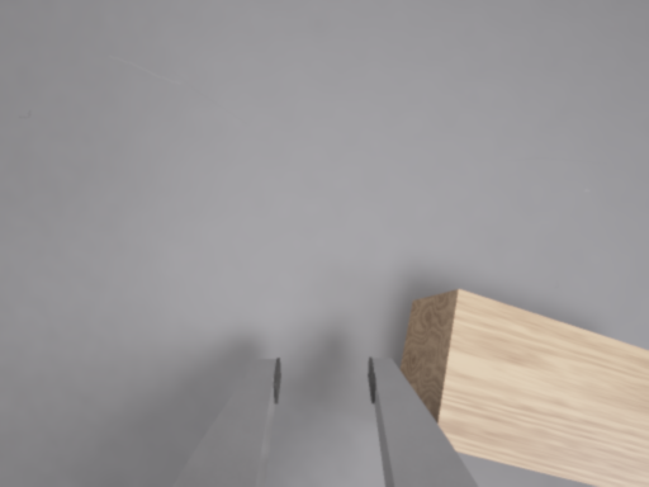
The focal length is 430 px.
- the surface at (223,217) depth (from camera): 0.199 metres
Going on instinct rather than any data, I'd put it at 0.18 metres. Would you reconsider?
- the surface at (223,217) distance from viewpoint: 0.199 metres
